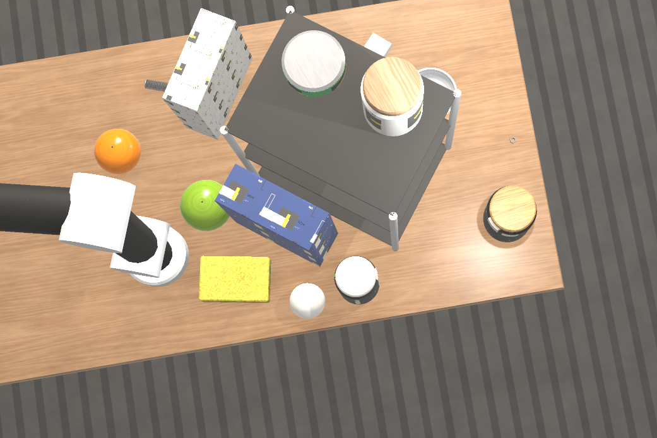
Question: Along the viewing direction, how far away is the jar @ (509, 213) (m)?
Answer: About 1.82 m

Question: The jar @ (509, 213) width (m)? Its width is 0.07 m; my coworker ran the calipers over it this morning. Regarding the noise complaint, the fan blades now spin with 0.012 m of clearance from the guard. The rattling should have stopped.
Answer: 0.07 m

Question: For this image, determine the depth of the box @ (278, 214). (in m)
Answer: About 1.61 m

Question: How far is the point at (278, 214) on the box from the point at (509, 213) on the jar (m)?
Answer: About 0.34 m

